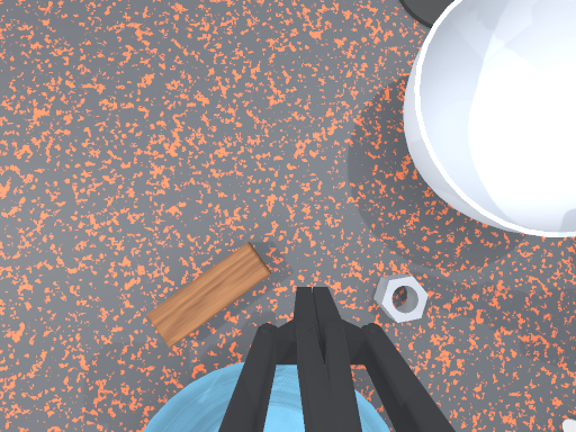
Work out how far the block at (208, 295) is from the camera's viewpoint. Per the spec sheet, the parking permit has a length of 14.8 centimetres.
19.6 centimetres.
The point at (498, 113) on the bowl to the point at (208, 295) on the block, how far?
28.4 centimetres.
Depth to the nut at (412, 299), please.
21.4 centimetres.
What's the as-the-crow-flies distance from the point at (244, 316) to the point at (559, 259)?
27.1 centimetres.
